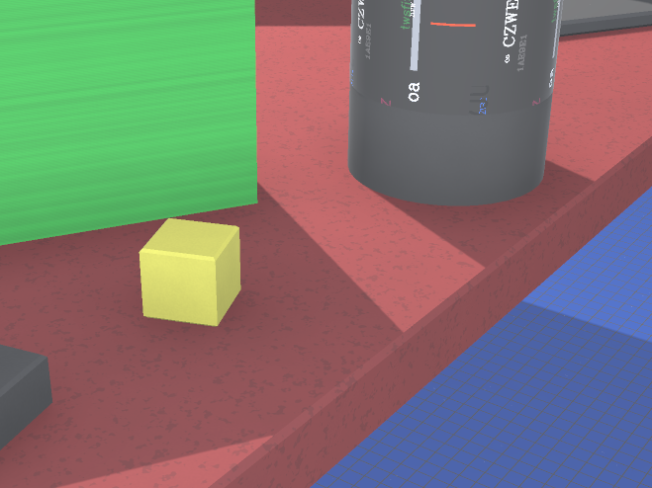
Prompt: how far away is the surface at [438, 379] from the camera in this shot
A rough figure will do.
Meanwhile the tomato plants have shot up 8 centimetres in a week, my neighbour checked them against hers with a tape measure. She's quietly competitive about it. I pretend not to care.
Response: 151 centimetres

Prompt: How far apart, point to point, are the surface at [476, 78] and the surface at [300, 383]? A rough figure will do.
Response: 16 centimetres

